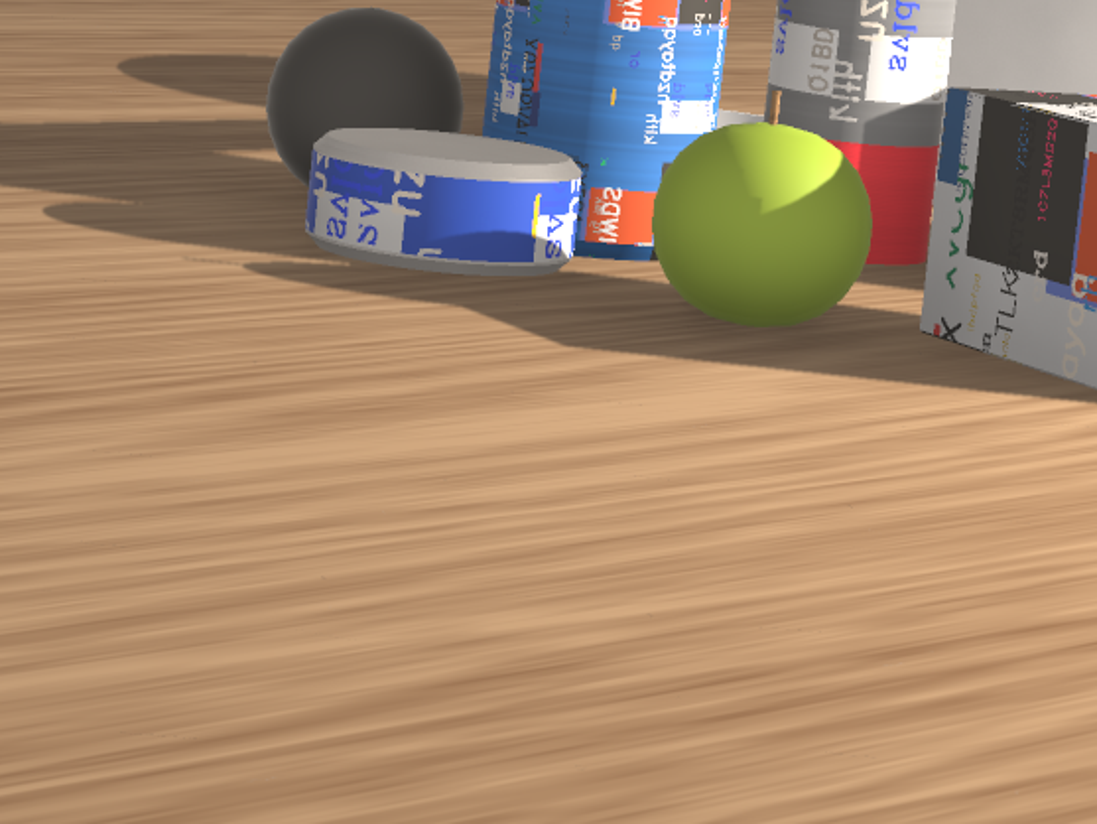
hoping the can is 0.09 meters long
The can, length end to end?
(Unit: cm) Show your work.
Distance ≈ 148.3 cm
Edge pixels: (310, 189), (575, 215)
Size in pixels = √((575 - 310)² + (215 - 189)²) = 266 px
Focal length ≈ 4770 px
Actual size = distance · size in pixels / focal length = 148.3 · 266 / 4770 = 8.3 cm
